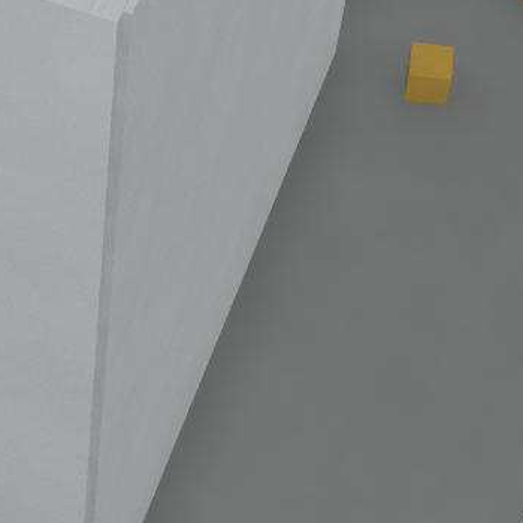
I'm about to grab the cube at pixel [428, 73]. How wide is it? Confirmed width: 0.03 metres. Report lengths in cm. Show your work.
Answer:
Actual span ≈ 3.0 cm (from the question)
Answer: 3.0 cm
